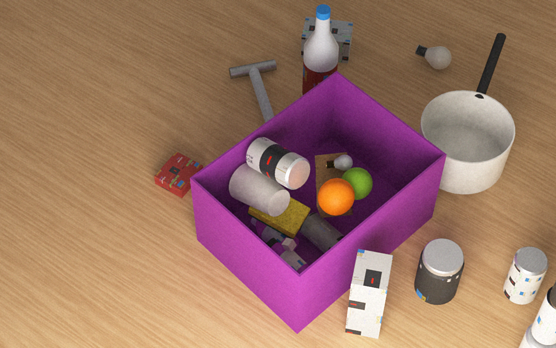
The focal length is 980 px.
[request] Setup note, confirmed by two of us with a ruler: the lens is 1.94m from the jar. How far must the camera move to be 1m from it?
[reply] 0.94m
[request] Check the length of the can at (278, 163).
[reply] roughly 0.14m
